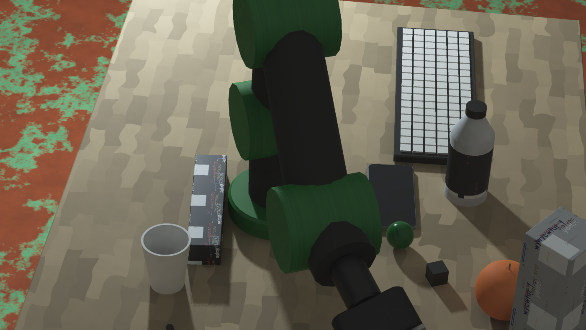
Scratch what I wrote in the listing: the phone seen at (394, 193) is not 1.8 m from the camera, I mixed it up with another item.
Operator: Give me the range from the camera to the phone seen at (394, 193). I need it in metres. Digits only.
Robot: 2.24
